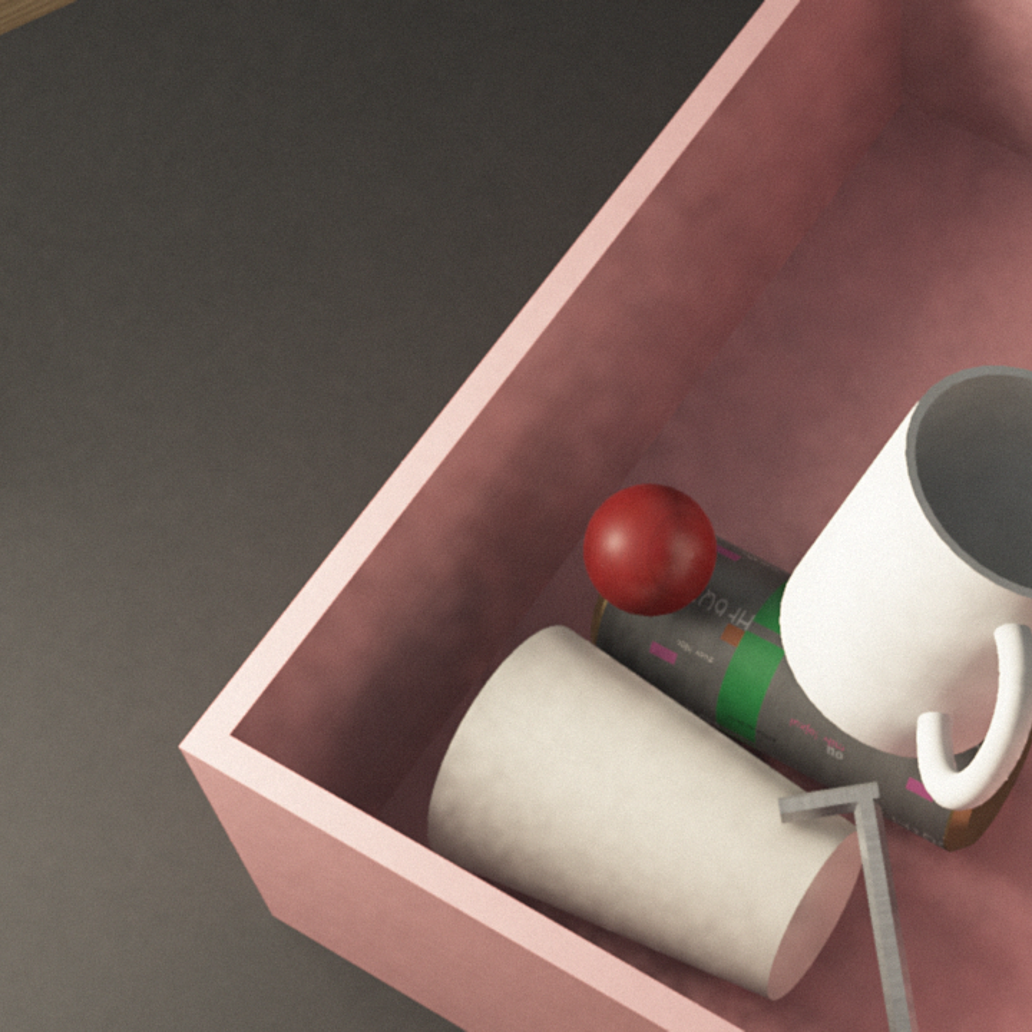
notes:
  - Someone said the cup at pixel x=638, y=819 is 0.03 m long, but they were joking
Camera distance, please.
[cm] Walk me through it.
Real size ≈ 12.4 cm
Edge pixels: (462, 721), (841, 911)
Size in pixels = √((841 - 462)² + (911 - 721)²) = 424 px
Focal length ≈ 2670 px
Depth = focal length · real size / size in pixels = 2670 · 12.4 / 424 = 78.1 cm
